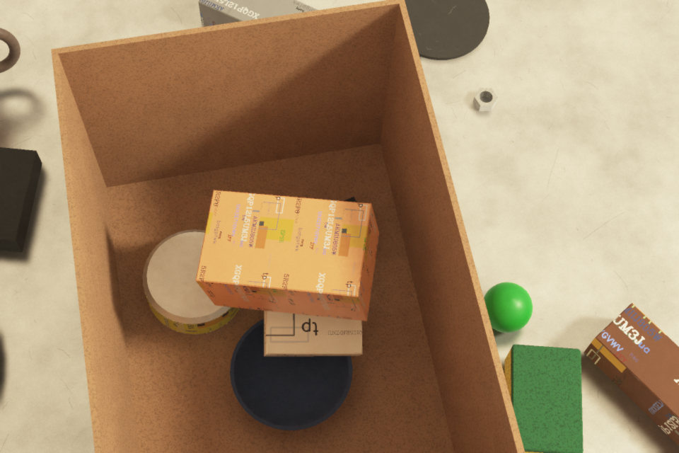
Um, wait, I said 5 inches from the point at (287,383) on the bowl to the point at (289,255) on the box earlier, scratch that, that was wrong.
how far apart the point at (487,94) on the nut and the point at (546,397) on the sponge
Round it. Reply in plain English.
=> About 12 inches.
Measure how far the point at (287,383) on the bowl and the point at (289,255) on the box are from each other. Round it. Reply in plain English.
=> approx 6 inches
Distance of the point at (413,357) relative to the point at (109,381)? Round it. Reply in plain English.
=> About 11 inches.
